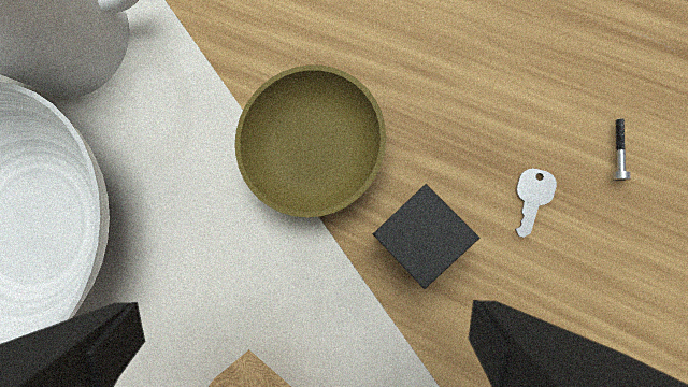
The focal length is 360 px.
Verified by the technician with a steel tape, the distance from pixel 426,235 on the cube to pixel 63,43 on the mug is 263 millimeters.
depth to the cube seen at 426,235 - 198 millimeters
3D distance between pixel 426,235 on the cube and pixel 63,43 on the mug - 263 millimeters
